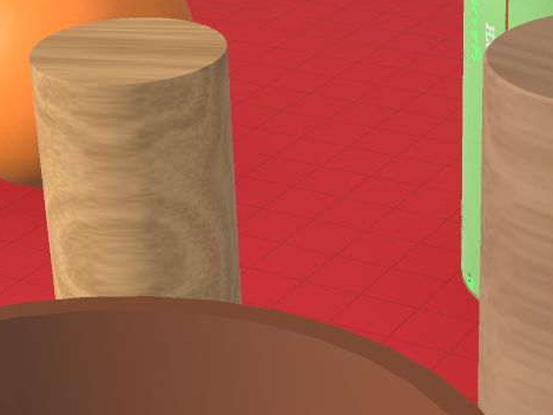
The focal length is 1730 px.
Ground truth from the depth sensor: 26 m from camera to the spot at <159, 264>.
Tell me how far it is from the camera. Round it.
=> It looks closer to 26 cm, so I'd double-check that 26 m.
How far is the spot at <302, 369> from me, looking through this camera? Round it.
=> 17 cm
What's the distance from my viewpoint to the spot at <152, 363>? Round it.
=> 17 cm
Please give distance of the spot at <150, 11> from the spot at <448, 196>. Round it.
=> 8 cm
